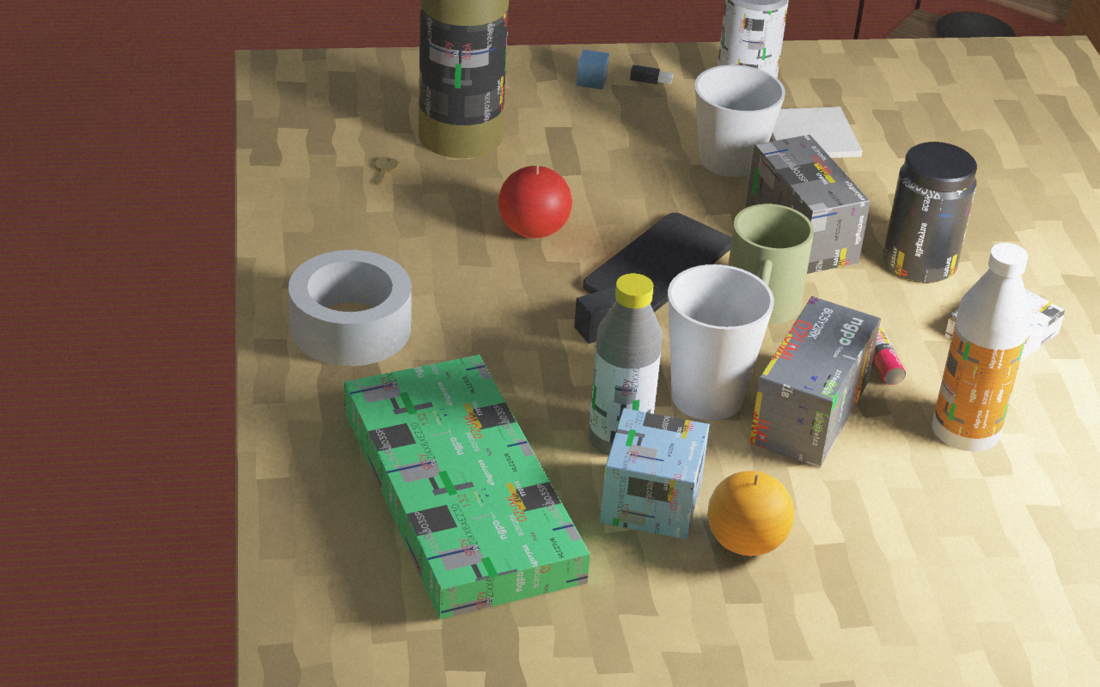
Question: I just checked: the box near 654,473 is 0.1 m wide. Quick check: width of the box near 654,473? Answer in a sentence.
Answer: No need to estimate: it's 0.1 m.

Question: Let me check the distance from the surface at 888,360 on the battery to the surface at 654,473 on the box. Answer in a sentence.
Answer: It comes to 0.4 m.

